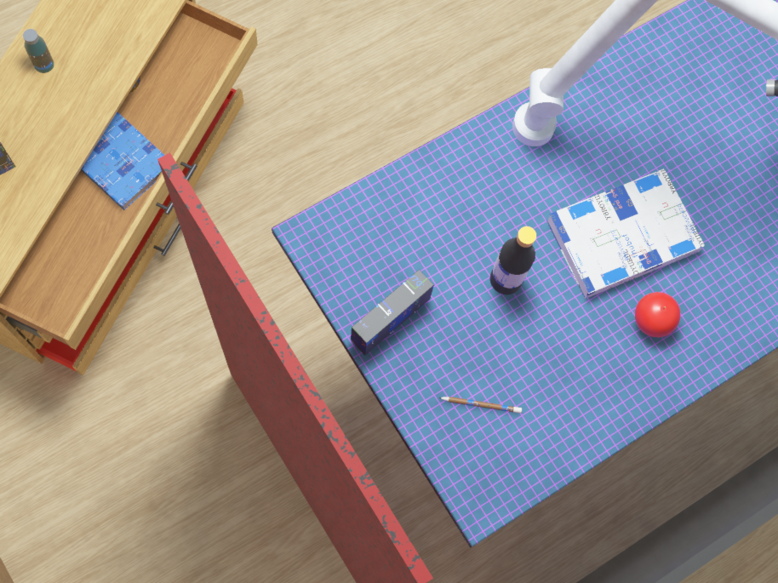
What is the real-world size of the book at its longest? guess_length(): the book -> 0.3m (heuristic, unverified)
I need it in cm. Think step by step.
Distance ≈ 211.5 cm
Edges: (564, 257), (684, 207)
Apparent span = √((684 - 564)² + (257 - 207)²) = 130 px
Focal length ≈ 1150 px
Real span = distance × apparent span / focal length = 211.5 × 130 / 1150 = 23.9 cm
